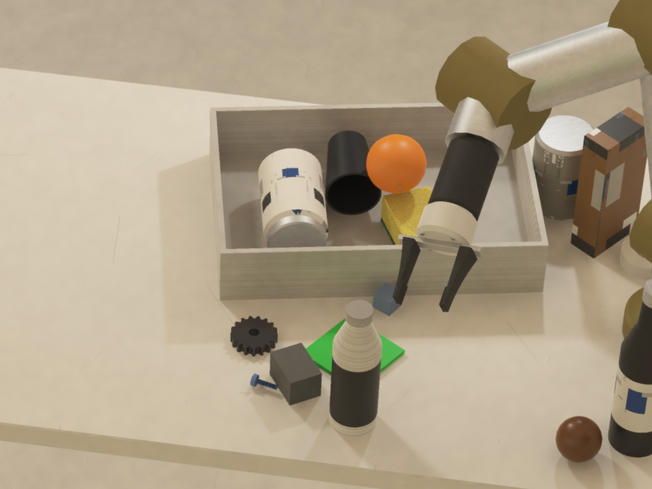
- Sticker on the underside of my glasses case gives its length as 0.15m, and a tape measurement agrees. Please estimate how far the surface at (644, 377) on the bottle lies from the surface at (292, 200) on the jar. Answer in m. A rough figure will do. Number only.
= 0.5
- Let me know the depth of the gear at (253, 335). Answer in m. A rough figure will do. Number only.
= 3.3
